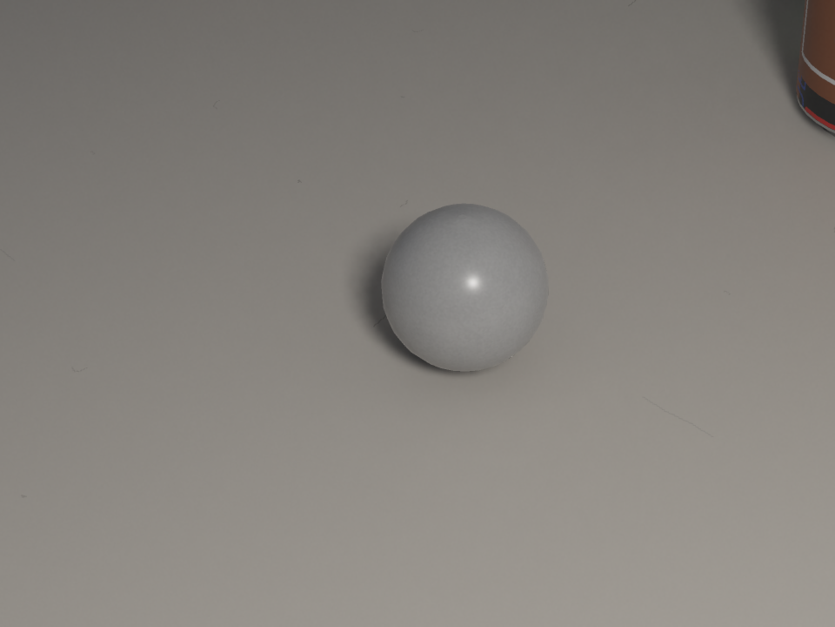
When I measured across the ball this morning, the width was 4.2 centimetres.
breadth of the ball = 4.2 centimetres.
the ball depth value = 39.3 centimetres.
